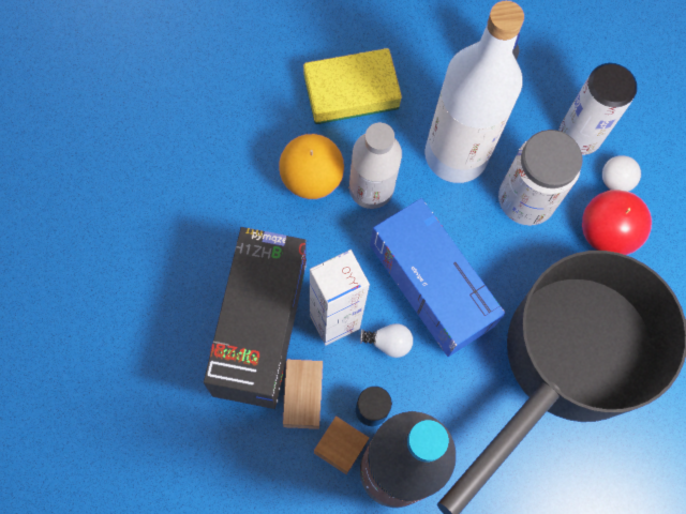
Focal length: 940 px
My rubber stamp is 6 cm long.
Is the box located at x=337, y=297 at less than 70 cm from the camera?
no
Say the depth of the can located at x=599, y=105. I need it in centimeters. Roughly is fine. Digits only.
100
